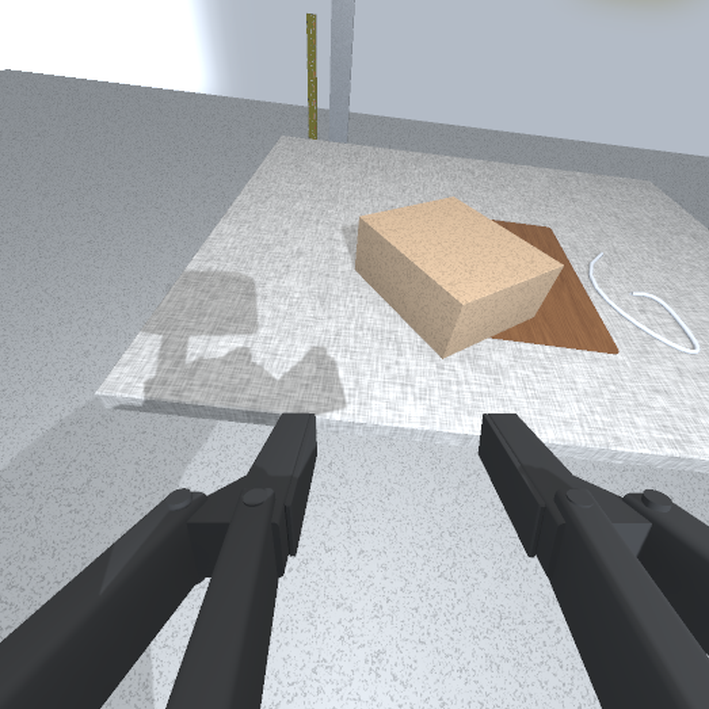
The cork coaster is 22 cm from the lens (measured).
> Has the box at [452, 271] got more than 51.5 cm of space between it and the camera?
No.
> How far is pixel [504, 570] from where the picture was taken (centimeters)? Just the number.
103.7
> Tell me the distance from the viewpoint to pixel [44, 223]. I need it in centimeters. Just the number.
209.4
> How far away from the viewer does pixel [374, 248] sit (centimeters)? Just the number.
47.2
